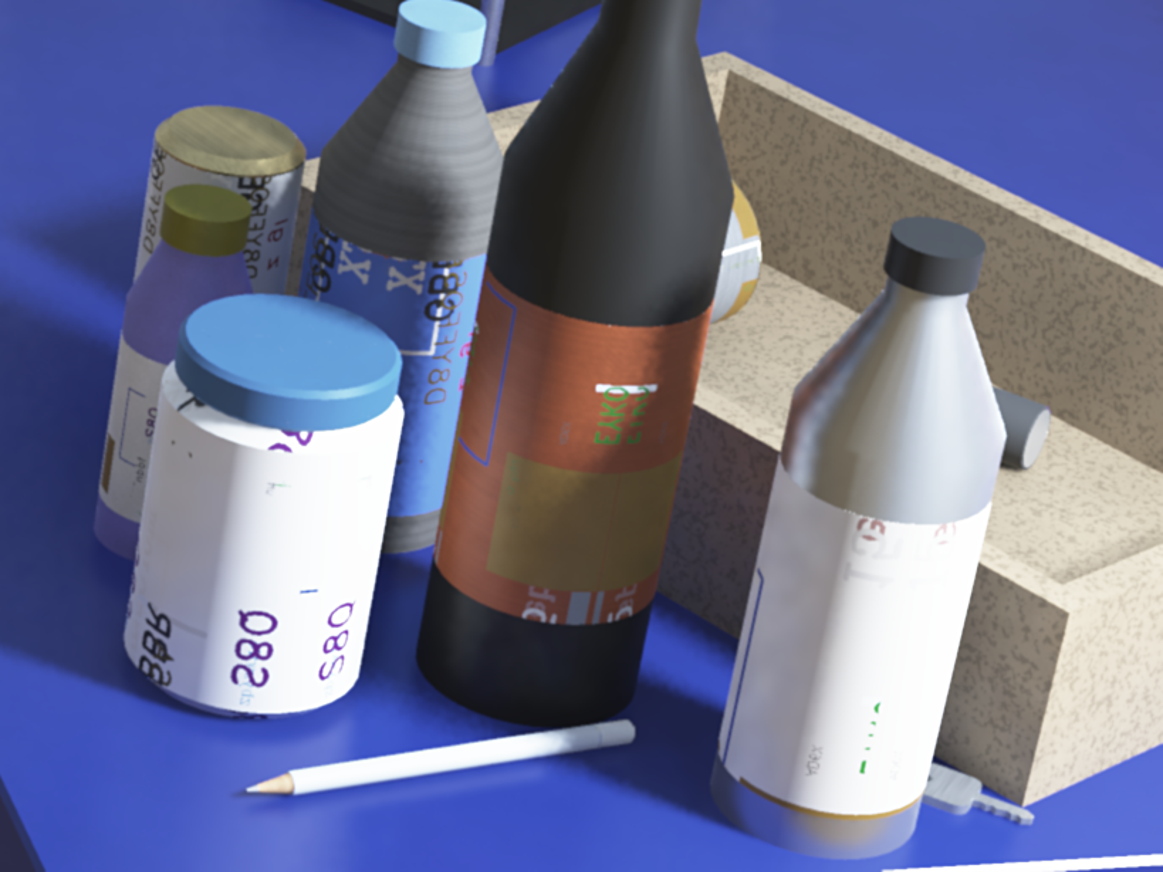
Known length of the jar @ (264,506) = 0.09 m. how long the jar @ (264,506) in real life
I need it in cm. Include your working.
Actual span ≈ 9.0 cm (your figure)
There's nothing to calculate: the length is 9.0 cm.
